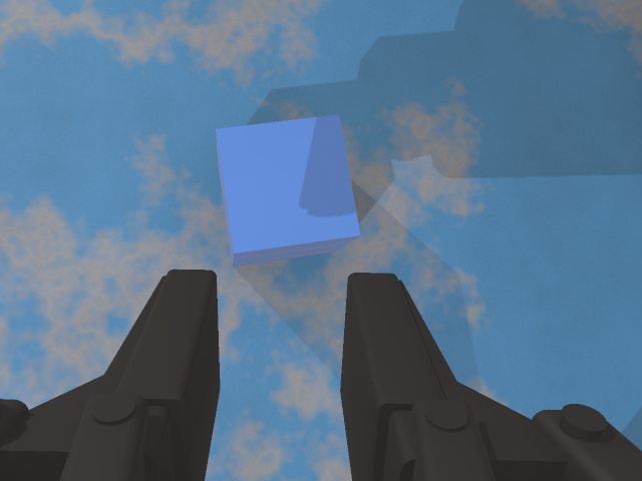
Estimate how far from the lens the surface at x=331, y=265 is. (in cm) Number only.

22.4

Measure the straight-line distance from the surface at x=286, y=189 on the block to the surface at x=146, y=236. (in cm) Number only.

6.4

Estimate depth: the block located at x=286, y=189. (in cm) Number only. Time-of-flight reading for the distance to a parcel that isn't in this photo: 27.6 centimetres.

18.4

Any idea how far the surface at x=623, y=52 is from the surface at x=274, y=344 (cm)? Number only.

19.3

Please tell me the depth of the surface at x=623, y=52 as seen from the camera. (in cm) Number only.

25.8

